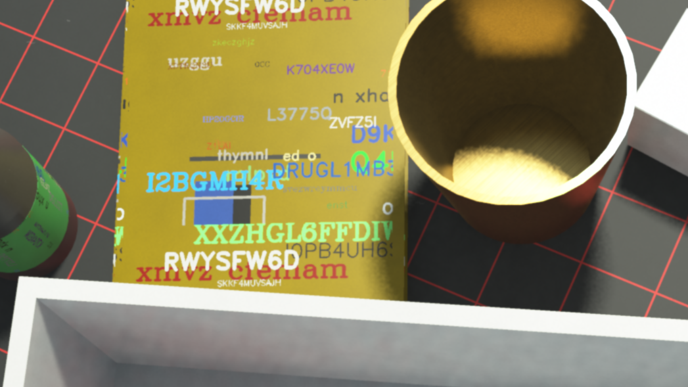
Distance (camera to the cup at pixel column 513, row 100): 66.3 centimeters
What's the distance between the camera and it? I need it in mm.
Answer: 663 millimetres
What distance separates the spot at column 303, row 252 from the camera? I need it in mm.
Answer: 650 millimetres
